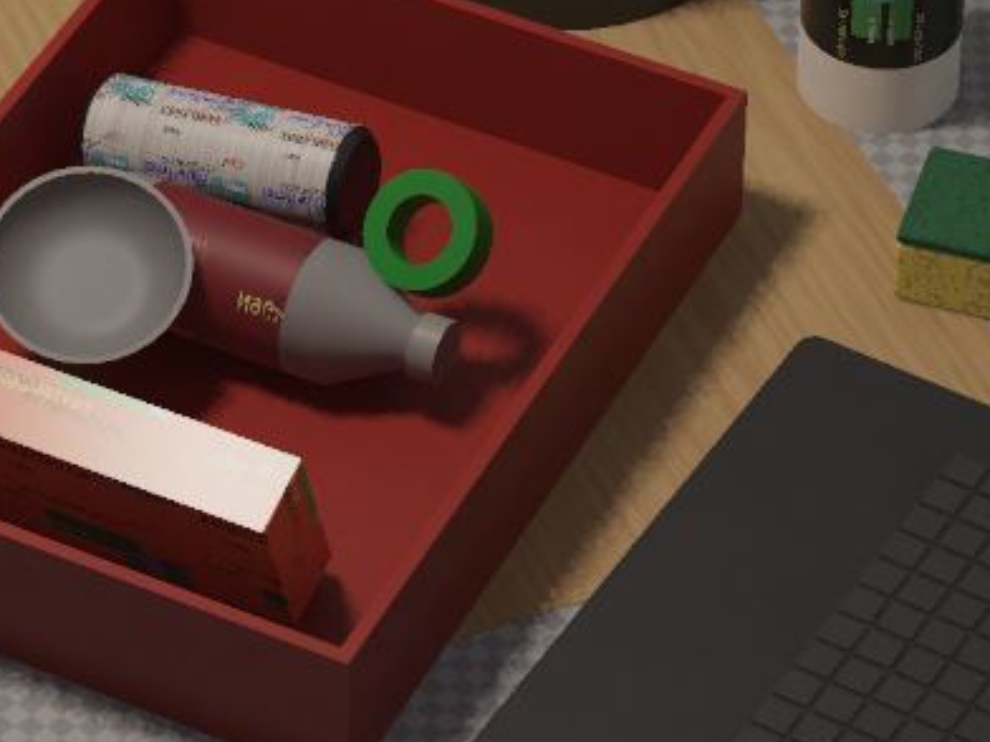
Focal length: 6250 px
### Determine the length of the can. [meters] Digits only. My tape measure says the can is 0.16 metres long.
0.16

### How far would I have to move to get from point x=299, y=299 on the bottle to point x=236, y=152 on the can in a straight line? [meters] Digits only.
0.12

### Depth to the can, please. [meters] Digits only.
3.24

